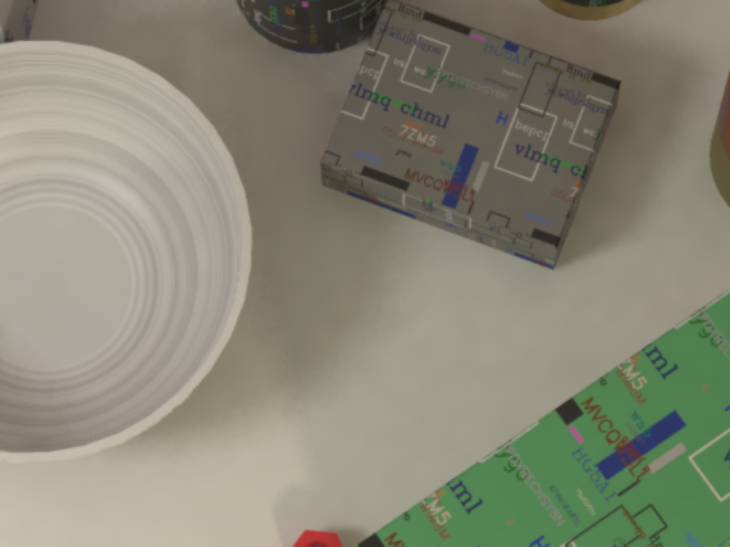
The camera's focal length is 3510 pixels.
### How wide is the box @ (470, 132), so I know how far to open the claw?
0.09 metres

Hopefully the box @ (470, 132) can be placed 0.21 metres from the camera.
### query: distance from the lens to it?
1.24 metres

